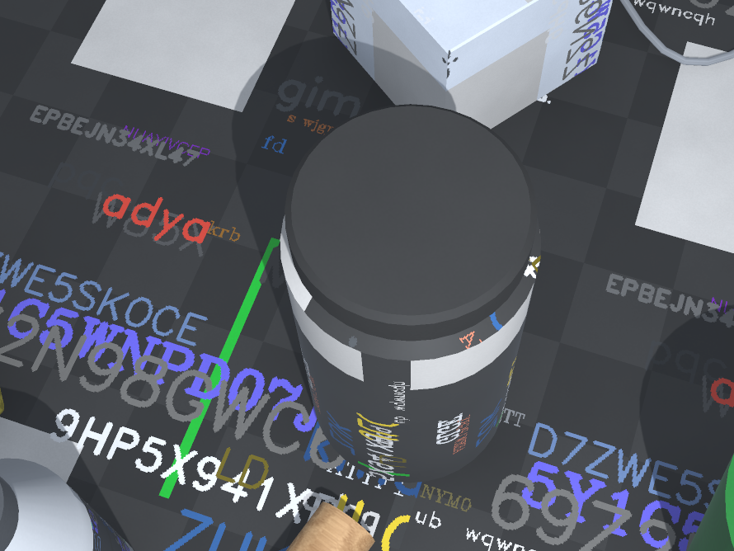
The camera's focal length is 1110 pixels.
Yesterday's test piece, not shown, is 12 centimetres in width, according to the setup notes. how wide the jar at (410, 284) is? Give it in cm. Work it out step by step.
Depth ~ 32.8 cm
Edges: (281, 261), (525, 320)
Apparent size = sqrt((525 - 281)**2 + (320 - 261)**2) = 251 px
Real size = depth * apparent size / focal length = 32.8 * 251 / 1110 = 7.4 cm
